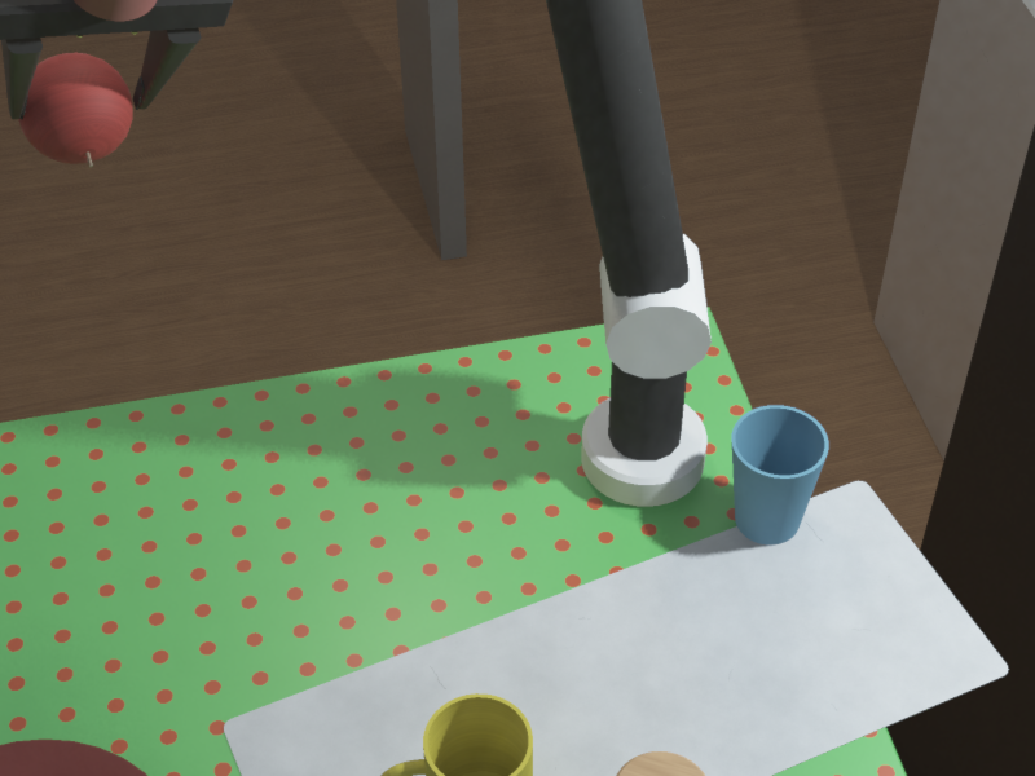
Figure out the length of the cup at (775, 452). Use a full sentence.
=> The overall length of the cup at (775, 452) works out to 0.11 meters.
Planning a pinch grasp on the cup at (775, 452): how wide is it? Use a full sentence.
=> The physical width of the cup at (775, 452) comes out to 0.07 meters.
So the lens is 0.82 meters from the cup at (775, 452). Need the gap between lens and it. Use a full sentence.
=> The distance from the camera to the cup at (775, 452) is 0.82 meters.
